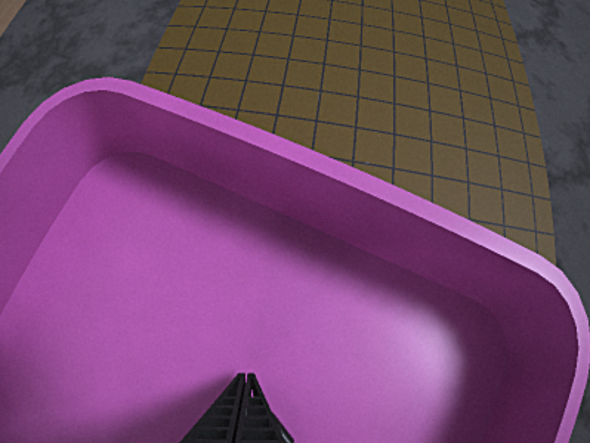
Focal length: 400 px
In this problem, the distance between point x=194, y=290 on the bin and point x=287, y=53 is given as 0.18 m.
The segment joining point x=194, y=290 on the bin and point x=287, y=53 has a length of 0.18 m.
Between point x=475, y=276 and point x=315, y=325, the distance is 0.086 m.
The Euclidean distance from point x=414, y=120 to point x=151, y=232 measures 0.185 m.
